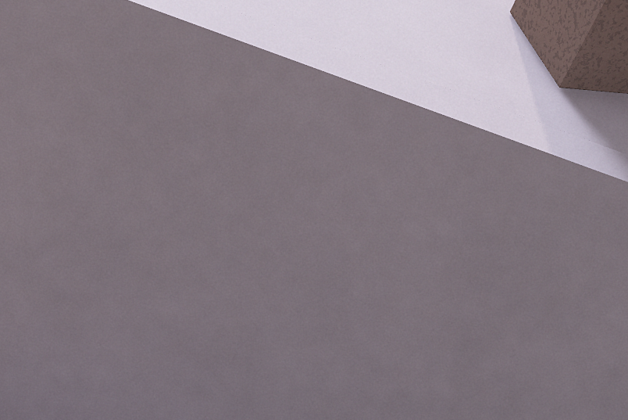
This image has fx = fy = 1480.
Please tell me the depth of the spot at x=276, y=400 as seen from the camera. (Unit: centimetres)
51 cm
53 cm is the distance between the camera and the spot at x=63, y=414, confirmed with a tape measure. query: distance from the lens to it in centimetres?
53 cm
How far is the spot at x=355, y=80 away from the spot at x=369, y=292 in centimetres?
8 cm
